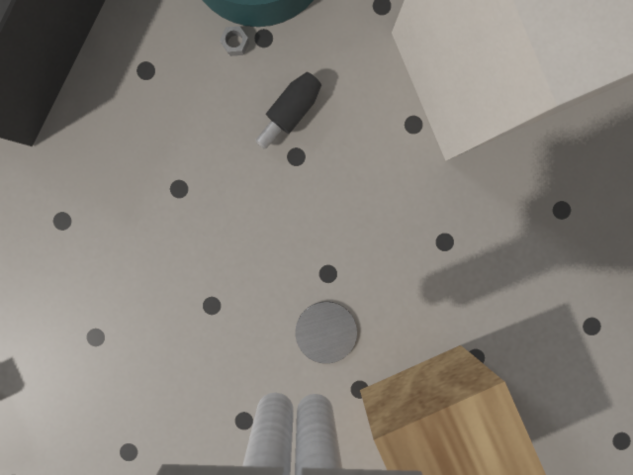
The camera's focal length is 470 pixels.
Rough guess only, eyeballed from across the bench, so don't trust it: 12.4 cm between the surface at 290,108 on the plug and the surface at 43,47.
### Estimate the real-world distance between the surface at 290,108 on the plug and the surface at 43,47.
Around 9.1 cm

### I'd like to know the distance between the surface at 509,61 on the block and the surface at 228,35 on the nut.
Around 11.6 cm

